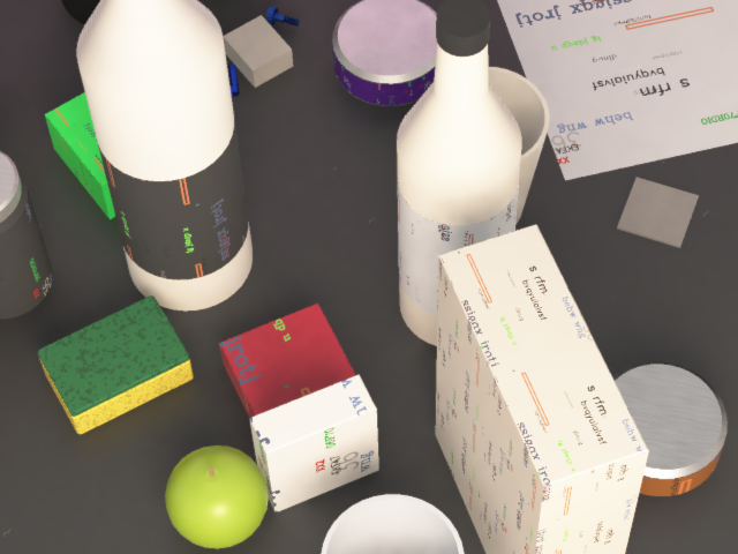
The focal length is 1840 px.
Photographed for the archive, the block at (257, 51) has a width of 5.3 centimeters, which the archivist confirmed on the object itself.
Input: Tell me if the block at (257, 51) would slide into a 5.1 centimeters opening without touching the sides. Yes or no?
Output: no
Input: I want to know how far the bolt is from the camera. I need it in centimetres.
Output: 159.8 centimeters
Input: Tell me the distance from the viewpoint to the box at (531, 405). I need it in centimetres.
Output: 111.7 centimeters
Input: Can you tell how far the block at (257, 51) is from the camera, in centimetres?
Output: 156.3 centimeters
